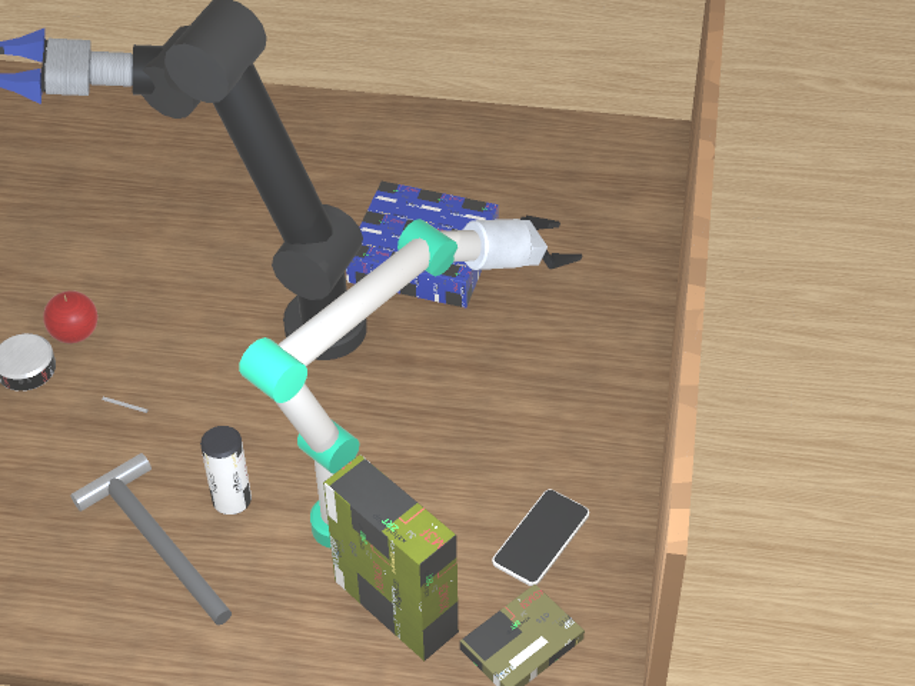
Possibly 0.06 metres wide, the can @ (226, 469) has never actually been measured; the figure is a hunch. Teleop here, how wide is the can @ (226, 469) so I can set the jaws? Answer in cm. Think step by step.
Depth ≈ 223.1 cm
Opposite edges: (206, 474), (245, 466)
Size in pixels = √((245 − 206)² + (474 − 466)²) = 40 px
Focal length ≈ 1710 px
True size = depth × size in pixels ÷ focal length = 223.1 × 40 ÷ 1710 = 5.2 cm
